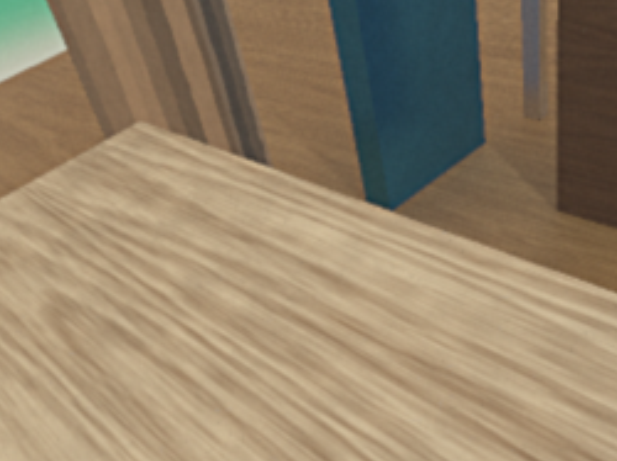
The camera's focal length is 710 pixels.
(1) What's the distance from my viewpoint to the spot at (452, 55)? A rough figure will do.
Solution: 2.2 meters
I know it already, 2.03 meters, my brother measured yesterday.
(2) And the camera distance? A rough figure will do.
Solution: 2.03 meters
